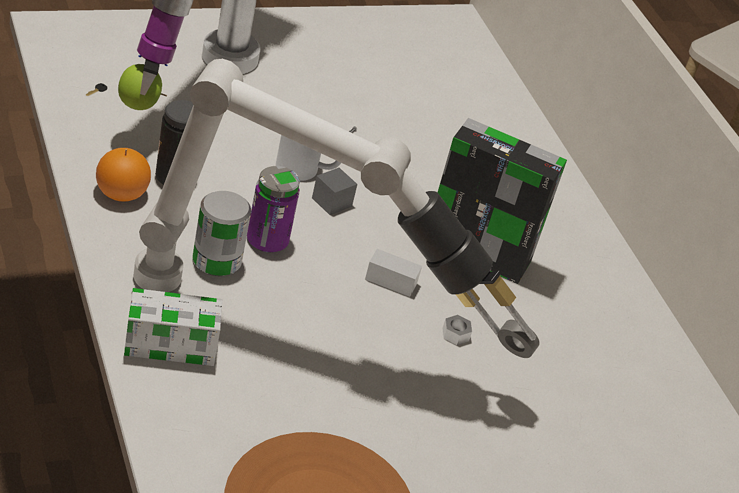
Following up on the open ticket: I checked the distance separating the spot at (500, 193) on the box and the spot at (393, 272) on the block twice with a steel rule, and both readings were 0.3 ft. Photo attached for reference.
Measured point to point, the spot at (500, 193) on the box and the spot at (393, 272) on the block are 0.3 ft apart.
